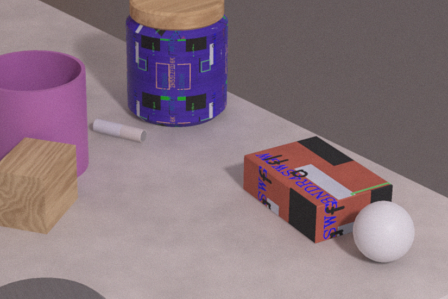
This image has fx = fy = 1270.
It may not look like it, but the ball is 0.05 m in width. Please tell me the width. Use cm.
5 cm.
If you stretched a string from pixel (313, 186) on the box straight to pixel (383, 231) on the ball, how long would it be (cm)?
9.5 cm.
